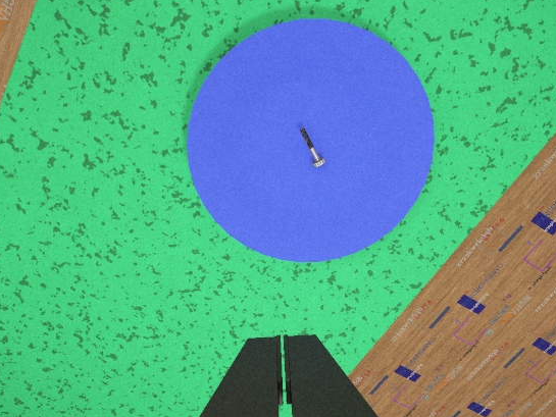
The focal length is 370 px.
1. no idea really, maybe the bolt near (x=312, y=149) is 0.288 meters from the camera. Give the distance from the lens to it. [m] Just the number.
0.393
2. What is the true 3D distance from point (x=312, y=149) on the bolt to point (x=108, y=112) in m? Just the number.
0.217
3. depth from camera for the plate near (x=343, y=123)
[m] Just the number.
0.393
